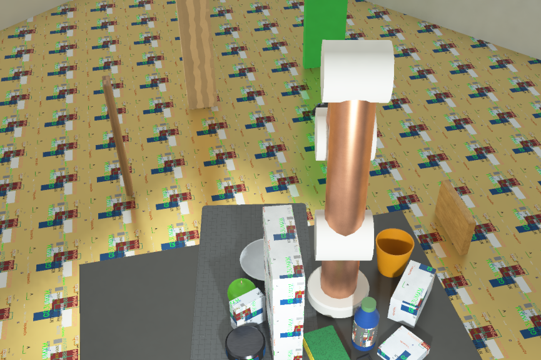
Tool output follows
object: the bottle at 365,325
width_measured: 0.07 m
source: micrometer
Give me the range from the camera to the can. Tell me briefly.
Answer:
That's 1.84 m.
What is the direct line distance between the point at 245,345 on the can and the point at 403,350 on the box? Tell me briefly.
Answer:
Straight line: 0.45 m.
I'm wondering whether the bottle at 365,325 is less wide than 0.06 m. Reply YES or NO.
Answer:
NO
